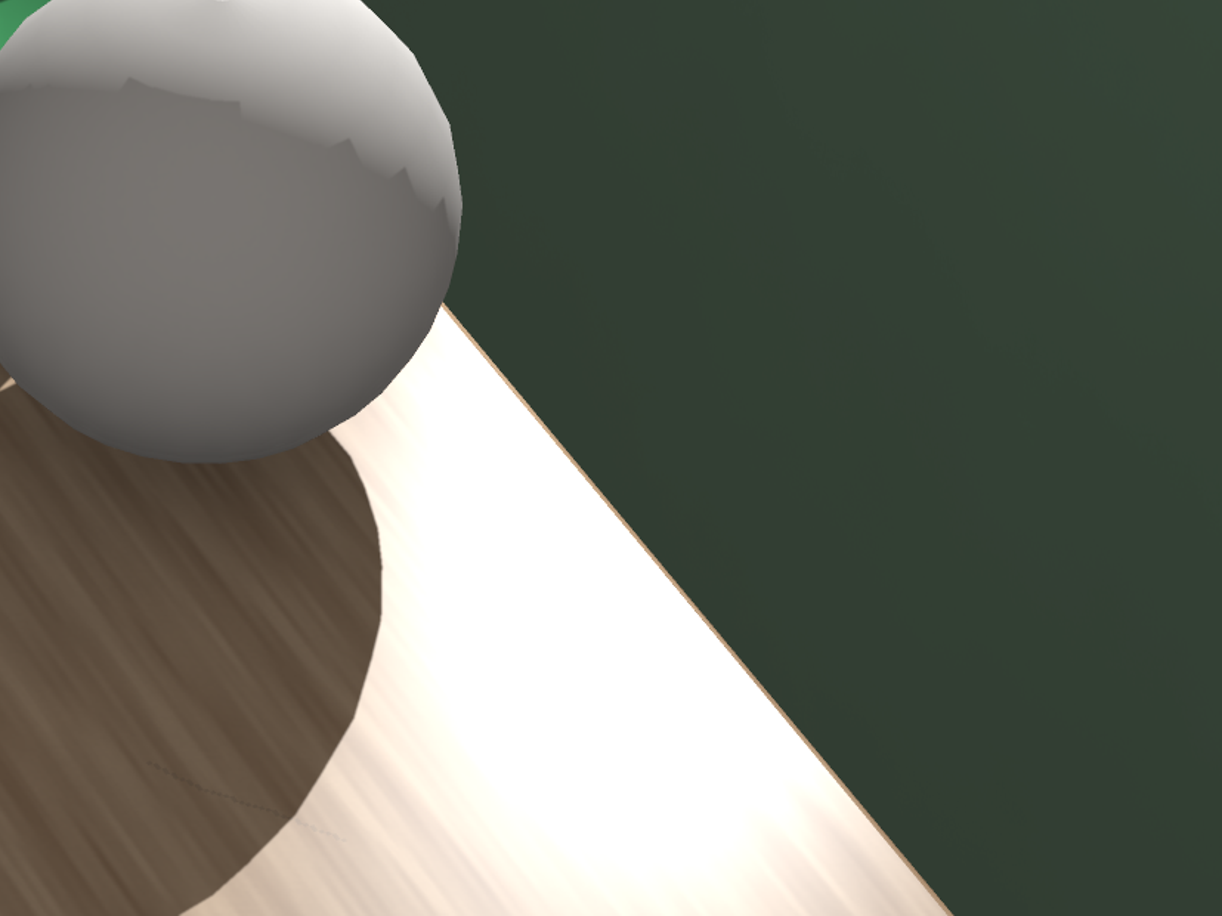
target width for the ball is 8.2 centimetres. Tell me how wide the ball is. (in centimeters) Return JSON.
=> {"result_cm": 5.6}
